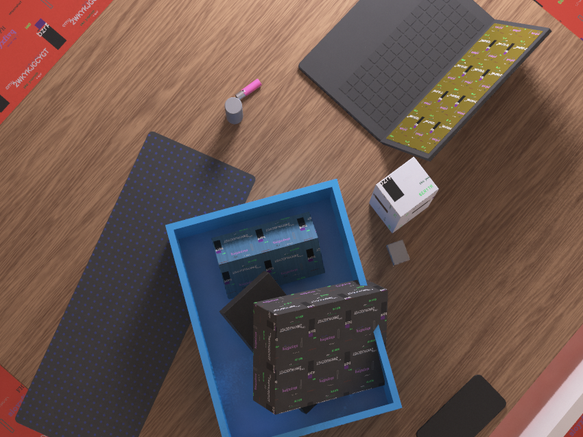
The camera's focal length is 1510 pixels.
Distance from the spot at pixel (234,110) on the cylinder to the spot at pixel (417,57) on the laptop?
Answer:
0.35m.
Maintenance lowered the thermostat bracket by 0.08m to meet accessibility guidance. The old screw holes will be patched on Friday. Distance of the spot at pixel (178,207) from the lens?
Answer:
2.66m.
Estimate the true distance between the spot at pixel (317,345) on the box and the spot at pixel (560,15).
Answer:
1.45m.
